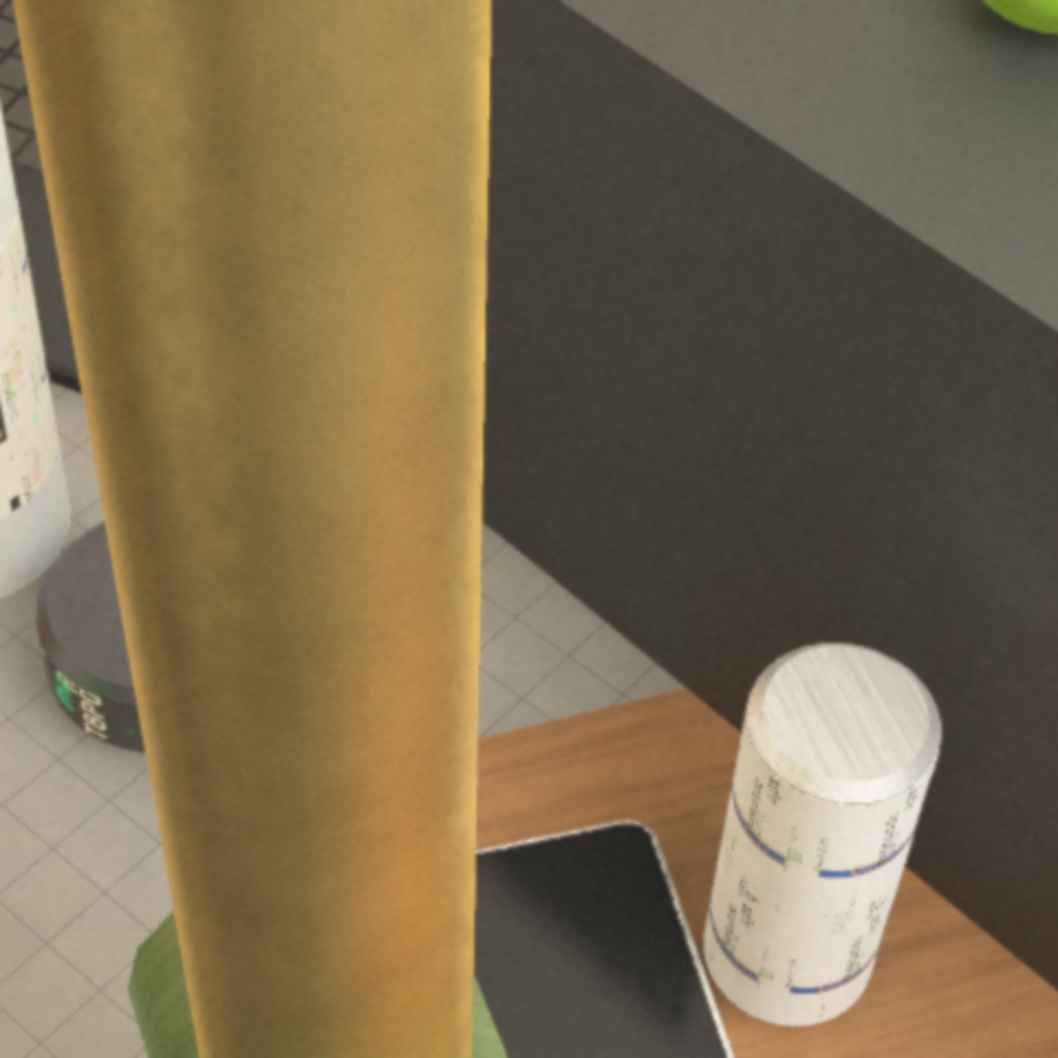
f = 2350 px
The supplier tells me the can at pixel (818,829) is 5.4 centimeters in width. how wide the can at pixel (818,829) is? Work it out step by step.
Physical size = 5.4 cm, as given
There's nothing to calculate: the width is 5.4 cm.
